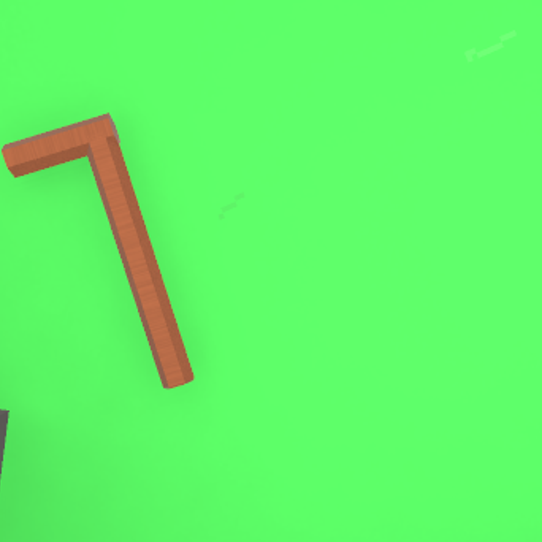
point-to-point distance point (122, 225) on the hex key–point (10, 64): 0.025 metres.
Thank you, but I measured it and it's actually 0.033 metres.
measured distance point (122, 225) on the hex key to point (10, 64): 0.033 metres.
